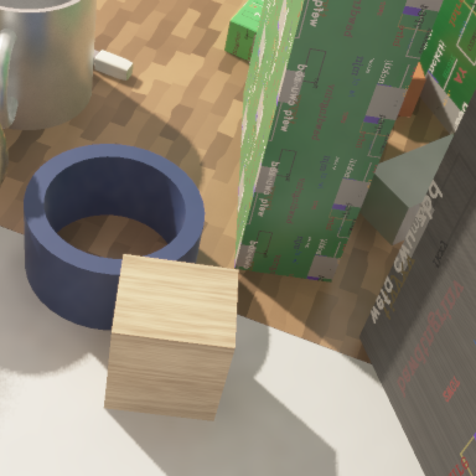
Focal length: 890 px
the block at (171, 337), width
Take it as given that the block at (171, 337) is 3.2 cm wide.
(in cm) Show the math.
True size ~ 3.2 cm (given)
Answer: 3.2 cm
